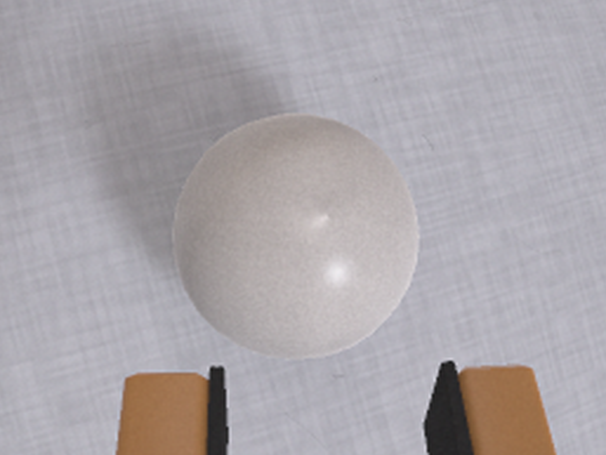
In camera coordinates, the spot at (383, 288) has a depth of 6 inches.
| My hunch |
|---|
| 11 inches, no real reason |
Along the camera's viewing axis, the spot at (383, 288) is 6 inches out.
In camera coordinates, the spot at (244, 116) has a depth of 8 inches.
